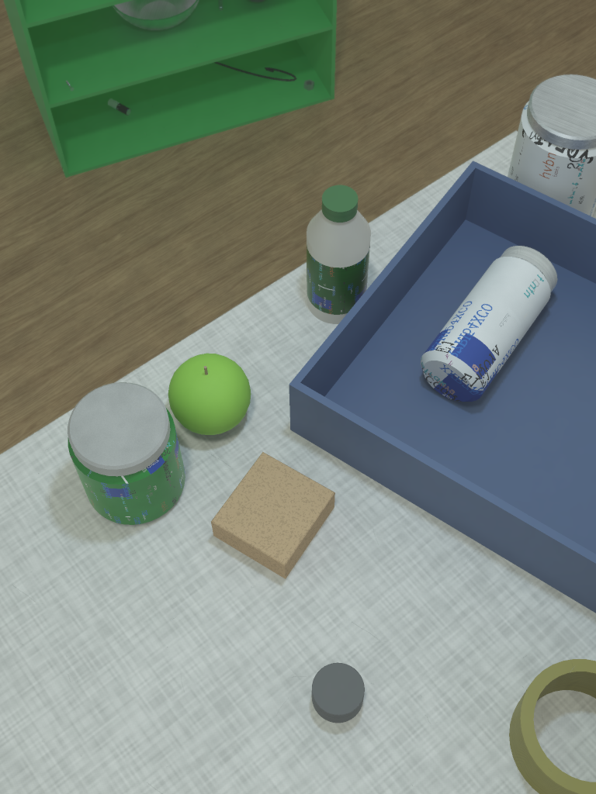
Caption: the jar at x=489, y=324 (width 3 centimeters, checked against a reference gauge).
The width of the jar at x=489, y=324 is 3 centimeters.
